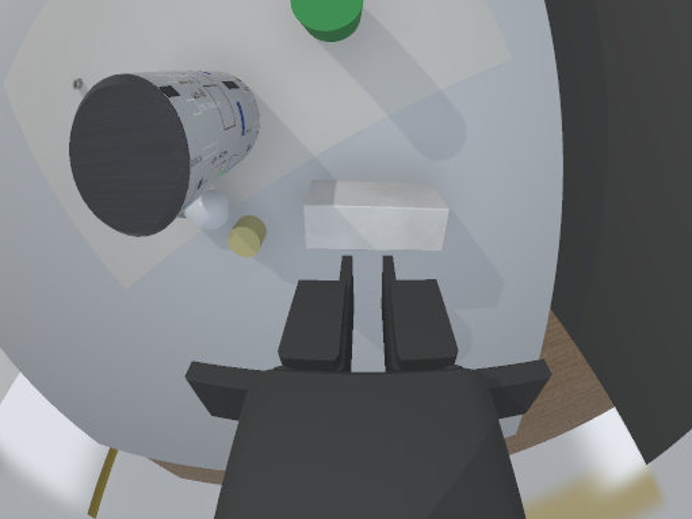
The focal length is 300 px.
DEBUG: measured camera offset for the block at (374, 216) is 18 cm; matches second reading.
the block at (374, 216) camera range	18 cm
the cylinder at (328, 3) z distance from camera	11.6 cm
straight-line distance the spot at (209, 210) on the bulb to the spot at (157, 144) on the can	10.8 cm
